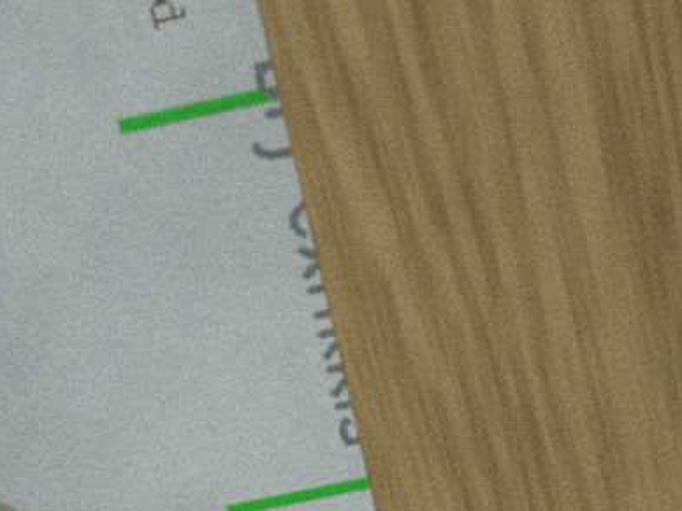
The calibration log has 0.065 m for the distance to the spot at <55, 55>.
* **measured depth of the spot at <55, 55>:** 0.065 m
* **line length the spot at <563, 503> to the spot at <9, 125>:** 0.057 m
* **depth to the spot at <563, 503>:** 0.079 m
